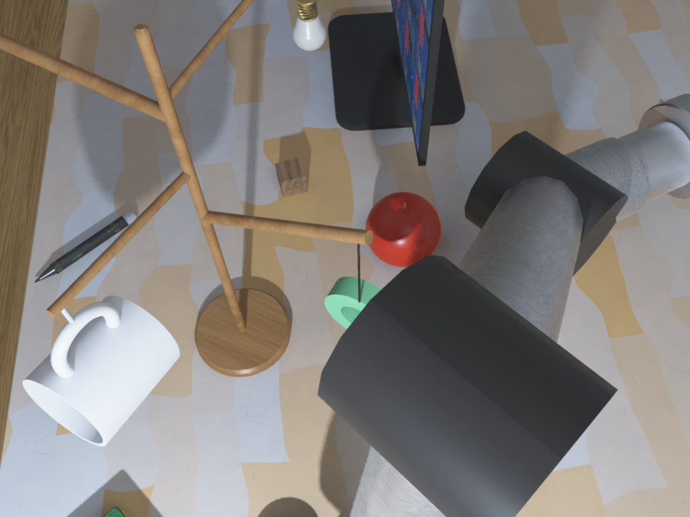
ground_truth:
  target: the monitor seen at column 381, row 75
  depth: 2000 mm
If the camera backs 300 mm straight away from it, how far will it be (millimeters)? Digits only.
2300
